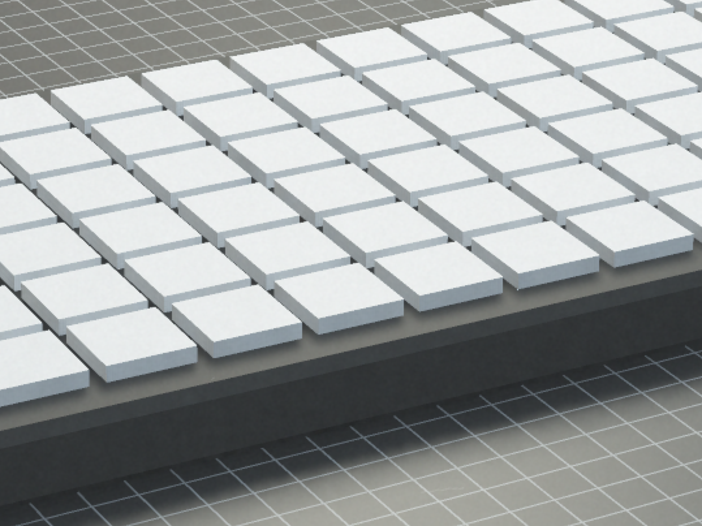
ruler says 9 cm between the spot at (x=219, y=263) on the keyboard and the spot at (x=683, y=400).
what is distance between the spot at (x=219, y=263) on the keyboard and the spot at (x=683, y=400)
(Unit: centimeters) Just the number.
9
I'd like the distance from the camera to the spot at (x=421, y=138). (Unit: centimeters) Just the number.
69.1
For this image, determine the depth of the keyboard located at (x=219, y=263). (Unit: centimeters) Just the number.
63.6
